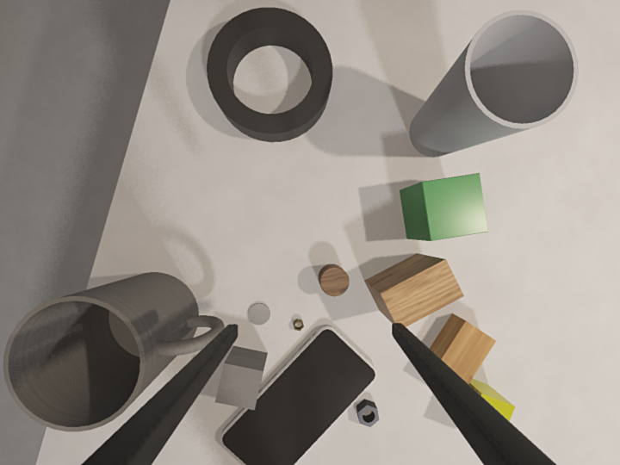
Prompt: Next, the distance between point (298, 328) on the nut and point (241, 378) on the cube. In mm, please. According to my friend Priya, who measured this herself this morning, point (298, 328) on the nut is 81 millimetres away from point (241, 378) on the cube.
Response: 81 millimetres

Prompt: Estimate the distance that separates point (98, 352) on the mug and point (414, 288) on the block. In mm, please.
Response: 339 millimetres

